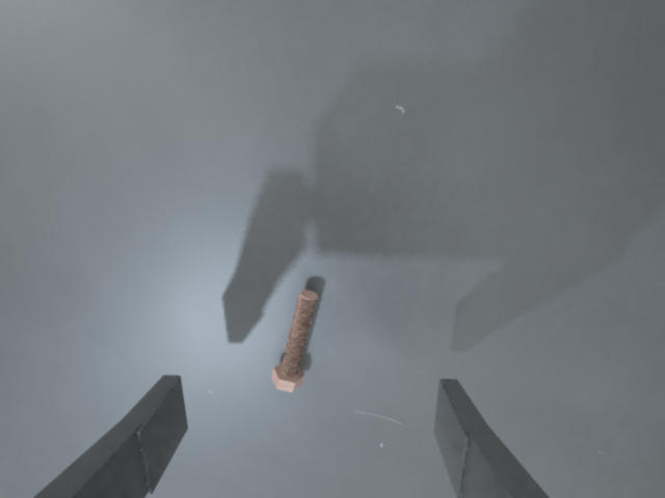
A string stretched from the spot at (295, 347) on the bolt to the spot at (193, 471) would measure 10.7 centimeters.
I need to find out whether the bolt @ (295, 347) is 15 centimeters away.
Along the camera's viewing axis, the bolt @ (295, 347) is 14 centimeters out.
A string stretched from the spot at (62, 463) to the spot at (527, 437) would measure 24.6 centimeters.
